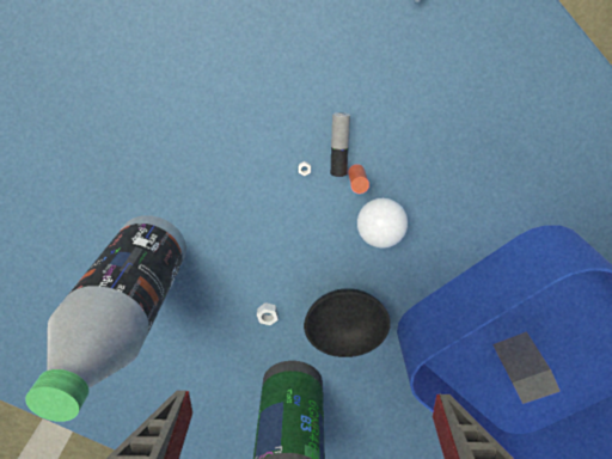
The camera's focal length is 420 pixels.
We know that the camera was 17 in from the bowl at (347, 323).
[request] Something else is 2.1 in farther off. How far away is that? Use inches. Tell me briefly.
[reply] That comes to 19.1 in.
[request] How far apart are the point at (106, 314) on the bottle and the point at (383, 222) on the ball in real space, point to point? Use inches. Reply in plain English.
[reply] Straight-line distance, the point at (106, 314) on the bottle to the point at (383, 222) on the ball: 8.2 in.
